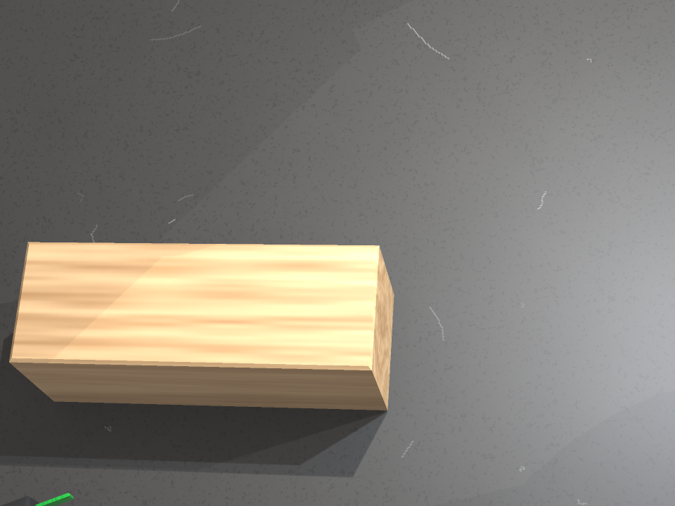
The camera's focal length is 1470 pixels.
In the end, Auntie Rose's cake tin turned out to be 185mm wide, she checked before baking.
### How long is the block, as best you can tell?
Approx. 164mm.

